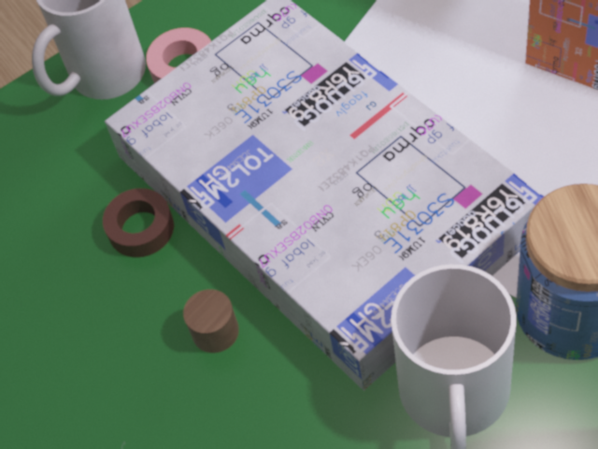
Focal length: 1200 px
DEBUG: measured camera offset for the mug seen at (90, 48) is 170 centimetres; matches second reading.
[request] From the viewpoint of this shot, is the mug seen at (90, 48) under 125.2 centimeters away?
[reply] no
